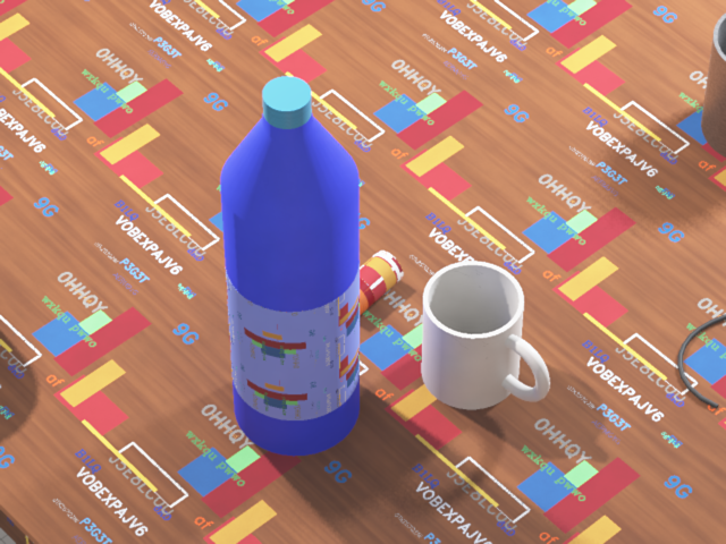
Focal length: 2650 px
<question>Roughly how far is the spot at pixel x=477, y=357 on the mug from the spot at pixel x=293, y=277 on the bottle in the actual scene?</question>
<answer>0.18 m</answer>
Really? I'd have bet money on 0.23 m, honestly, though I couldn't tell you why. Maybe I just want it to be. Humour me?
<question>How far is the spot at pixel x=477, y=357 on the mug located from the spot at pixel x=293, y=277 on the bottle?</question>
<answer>0.18 m</answer>
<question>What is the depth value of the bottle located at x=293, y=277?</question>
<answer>1.68 m</answer>
